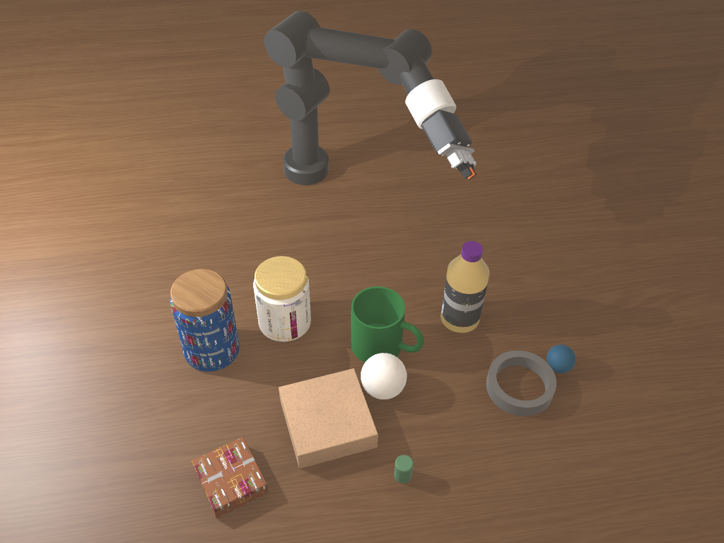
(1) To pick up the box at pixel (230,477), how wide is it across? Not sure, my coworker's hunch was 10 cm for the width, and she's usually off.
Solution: 7.5 cm.
